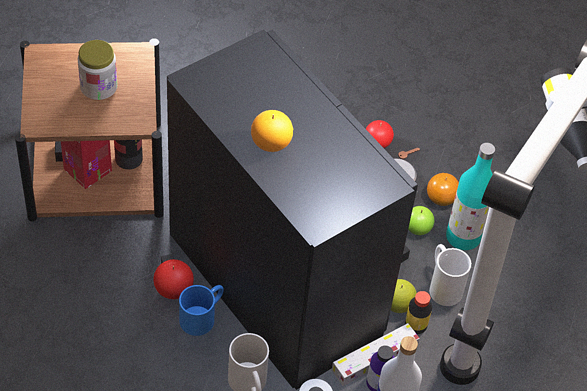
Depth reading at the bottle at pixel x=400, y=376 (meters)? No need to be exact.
Looks like 2.5 m.
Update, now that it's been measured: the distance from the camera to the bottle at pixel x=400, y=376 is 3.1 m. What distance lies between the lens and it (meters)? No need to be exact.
I'll go with the given 3.1 m.
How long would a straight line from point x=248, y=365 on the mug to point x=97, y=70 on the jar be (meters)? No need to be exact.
I get 0.8 m.
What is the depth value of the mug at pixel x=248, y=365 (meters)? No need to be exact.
The depth is 3.4 m.
